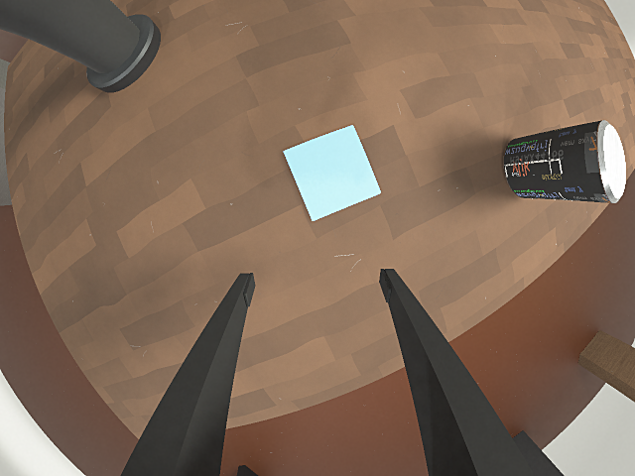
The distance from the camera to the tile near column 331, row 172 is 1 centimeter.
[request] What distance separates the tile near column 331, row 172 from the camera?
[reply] I think there's been a mix-up: it looks like 20.2 centimeters, not 1 centimeter.
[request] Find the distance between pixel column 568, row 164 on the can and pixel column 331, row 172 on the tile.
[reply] ~19.8 centimeters.
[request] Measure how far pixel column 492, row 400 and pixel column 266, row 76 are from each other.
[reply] ~233.2 centimeters.
